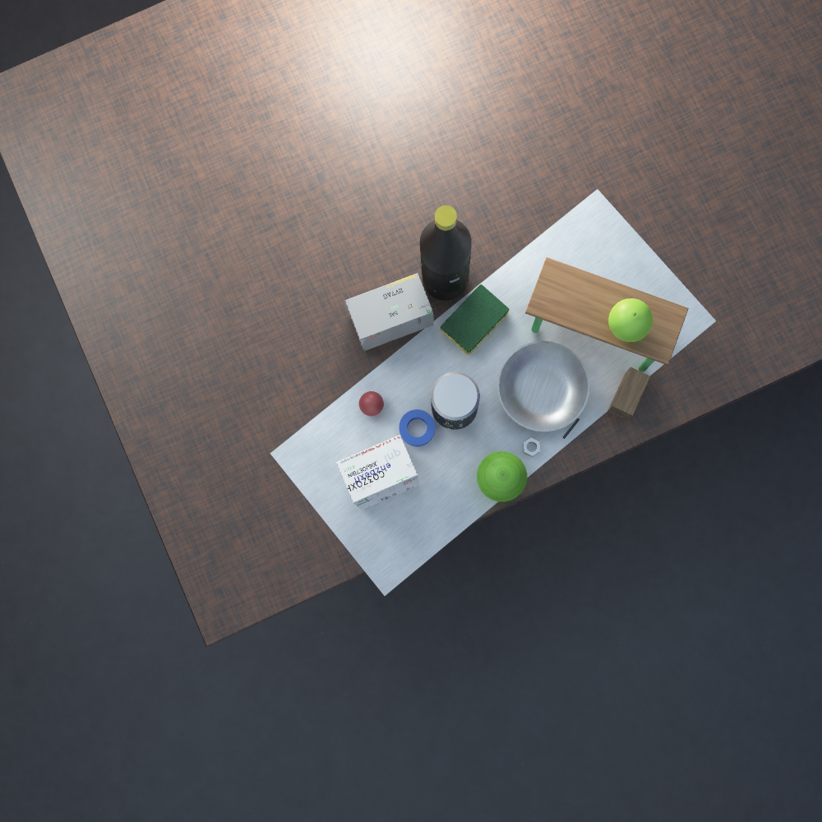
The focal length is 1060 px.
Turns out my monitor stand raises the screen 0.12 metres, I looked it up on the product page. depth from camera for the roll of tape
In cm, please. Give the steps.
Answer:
Actual size ~ 5.6 cm
Endpoints: (399, 427), (434, 427)
Size in pixels = 434 - 399 = 35 px
Distance from the camera = focal length * actual size / size in pixels = 1060 * 5.6 / 35 = 169.6 cm
